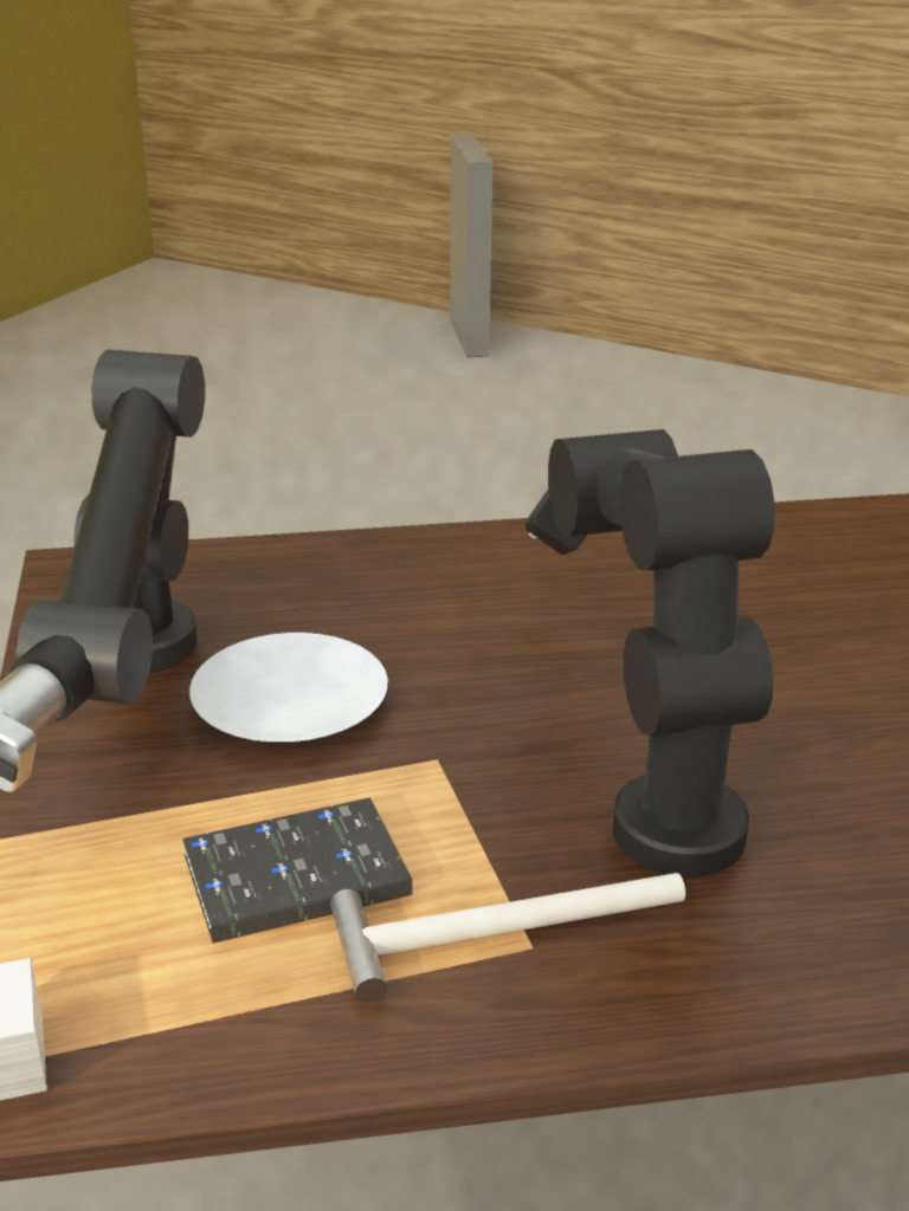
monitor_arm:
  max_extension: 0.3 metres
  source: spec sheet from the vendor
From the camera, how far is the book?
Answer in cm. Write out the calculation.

Physical size ≈ 18.3 cm
Opposite edges: (195, 891), (393, 843)
Apparent size = sqrt((393 - 195)^2 + (891 - 843)^2) = 204 px
Focal length ≈ 1470 px
Depth = focal length * physical size / apparent size = 1470 * 18.3 / 204 = 131.9 cm
